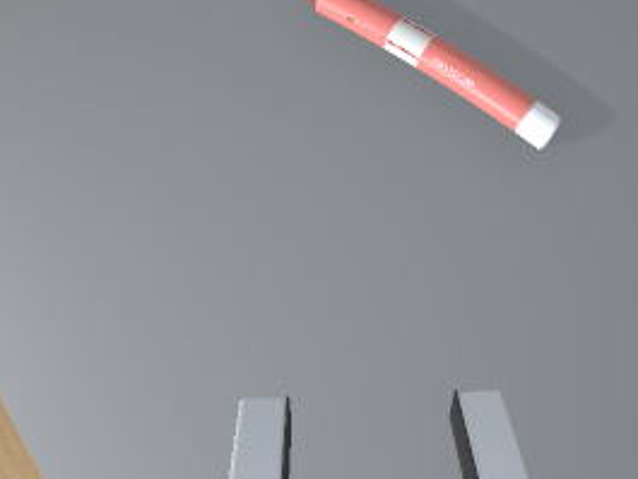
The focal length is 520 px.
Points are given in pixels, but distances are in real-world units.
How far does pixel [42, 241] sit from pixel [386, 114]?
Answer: 18 cm.
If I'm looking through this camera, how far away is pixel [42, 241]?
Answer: 24.4 cm.
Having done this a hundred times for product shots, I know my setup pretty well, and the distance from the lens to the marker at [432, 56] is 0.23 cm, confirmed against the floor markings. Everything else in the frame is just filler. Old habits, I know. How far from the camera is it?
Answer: About 18.1 cm, going by the photo. Is 0.23 cm a typo?
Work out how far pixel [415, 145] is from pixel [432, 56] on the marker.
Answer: 3.6 cm.
